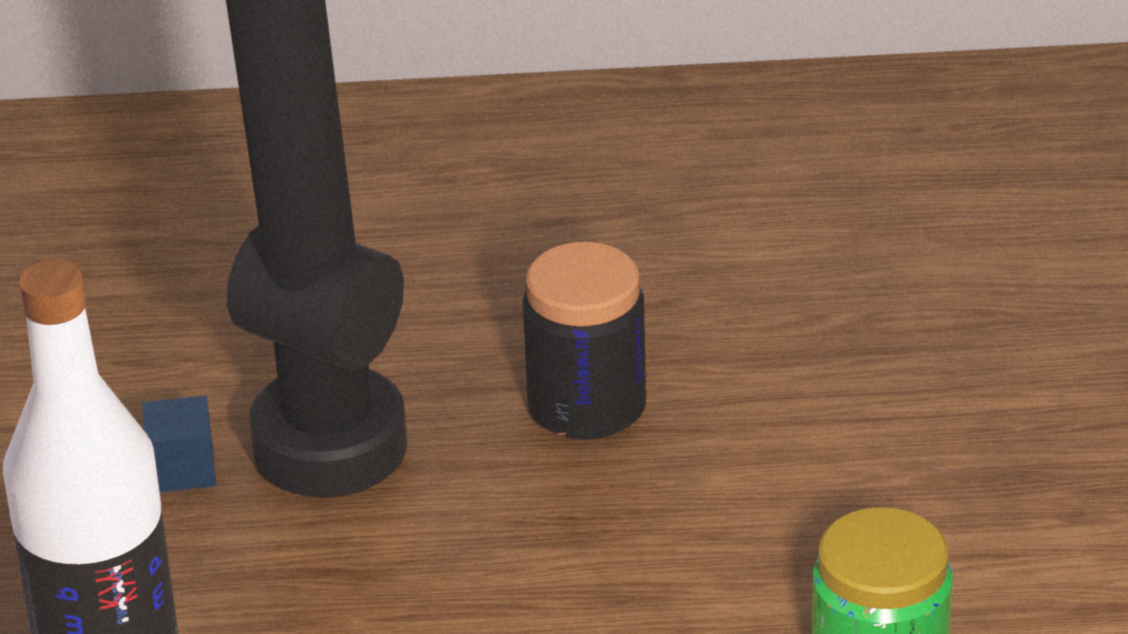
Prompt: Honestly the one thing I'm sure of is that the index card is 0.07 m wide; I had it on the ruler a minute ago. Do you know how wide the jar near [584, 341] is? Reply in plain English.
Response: Somewhere near 0.07 m.

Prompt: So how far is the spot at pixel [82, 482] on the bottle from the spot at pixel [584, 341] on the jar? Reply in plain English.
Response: They're about 0.38 m apart.

